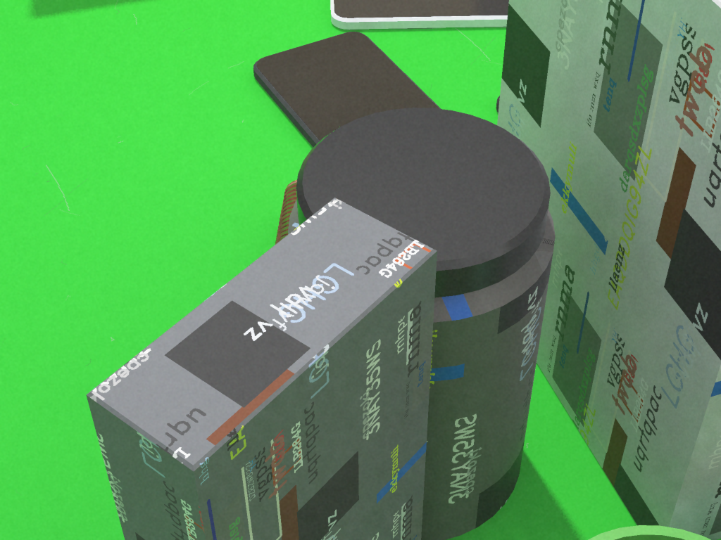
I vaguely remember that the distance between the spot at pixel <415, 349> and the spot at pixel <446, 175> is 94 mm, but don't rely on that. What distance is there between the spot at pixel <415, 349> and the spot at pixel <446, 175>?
67 mm
